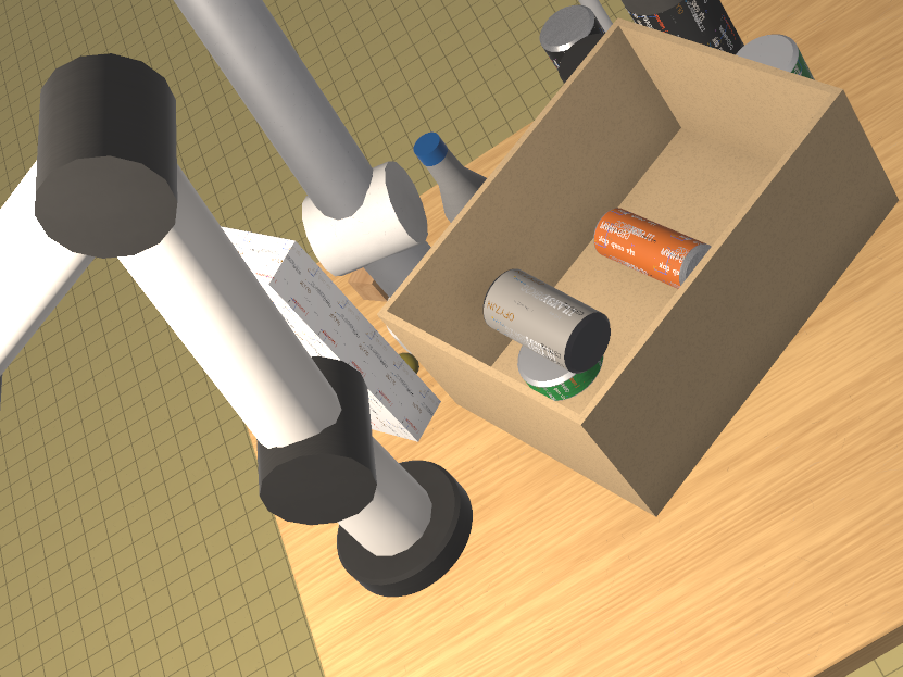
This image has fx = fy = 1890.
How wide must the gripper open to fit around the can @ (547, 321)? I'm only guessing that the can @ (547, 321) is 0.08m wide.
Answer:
0.06m
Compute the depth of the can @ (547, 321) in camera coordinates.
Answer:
1.85m
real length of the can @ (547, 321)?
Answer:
0.13m
